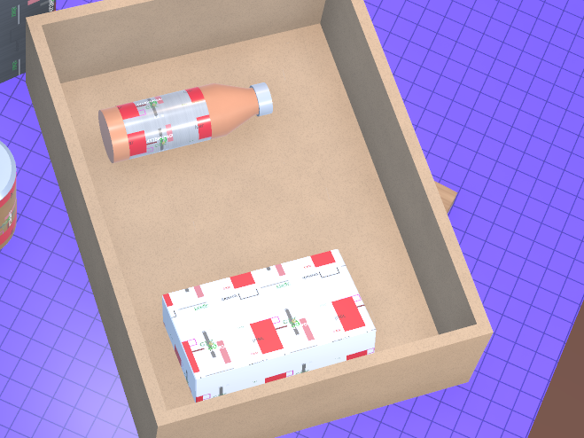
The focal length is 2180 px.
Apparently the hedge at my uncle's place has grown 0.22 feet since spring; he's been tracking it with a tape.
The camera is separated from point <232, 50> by 6.9 feet.
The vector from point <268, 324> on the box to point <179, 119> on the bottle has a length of 0.7 feet.
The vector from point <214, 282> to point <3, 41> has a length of 1 foot.
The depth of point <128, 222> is 6.6 feet.
